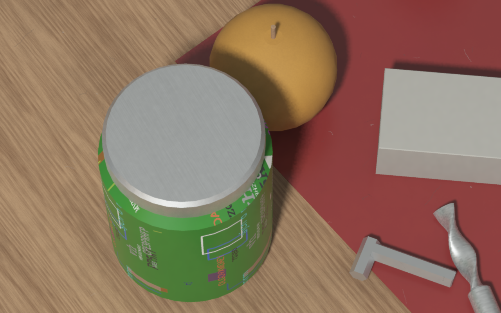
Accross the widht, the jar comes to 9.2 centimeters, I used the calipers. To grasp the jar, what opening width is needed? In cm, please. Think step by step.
True span ≈ 9.2 cm (from the question)
So the width is 9.2 cm.
